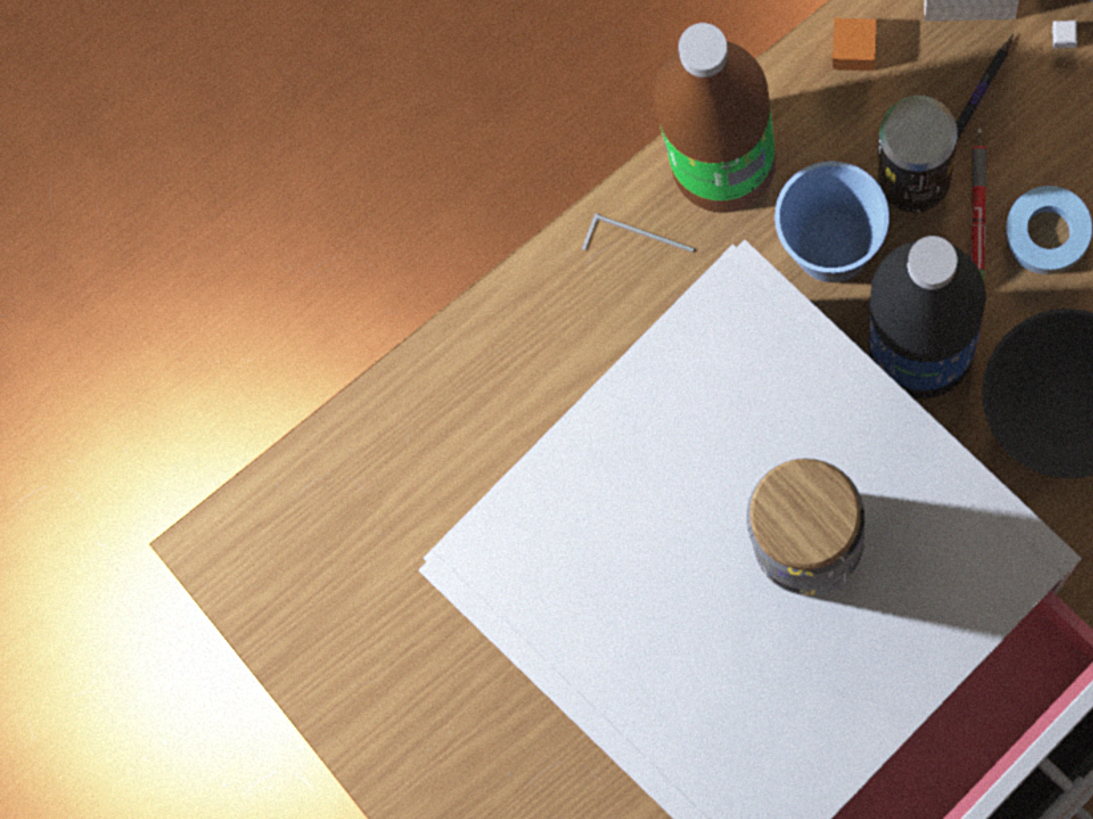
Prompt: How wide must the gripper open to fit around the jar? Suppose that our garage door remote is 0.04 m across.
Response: 0.07 m

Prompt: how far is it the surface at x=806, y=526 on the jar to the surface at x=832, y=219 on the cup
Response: 0.45 m

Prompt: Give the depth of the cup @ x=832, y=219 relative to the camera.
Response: 2.17 m

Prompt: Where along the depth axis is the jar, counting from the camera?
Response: 1.78 m

